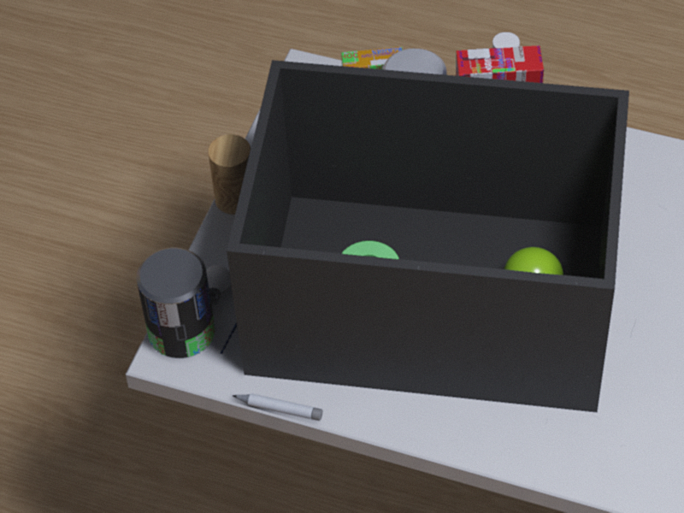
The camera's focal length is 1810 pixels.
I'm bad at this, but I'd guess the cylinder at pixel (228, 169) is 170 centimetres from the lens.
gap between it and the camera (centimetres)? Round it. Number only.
203
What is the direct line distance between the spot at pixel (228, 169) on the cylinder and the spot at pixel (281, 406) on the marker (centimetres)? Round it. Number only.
29
